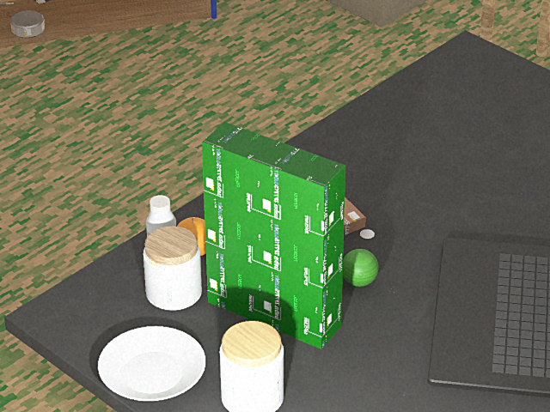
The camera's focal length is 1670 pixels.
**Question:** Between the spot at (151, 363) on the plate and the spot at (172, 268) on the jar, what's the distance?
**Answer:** 0.5 ft

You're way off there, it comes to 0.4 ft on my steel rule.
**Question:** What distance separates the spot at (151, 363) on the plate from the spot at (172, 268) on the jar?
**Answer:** 0.4 ft

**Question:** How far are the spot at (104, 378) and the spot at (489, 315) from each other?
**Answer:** 1.6 ft

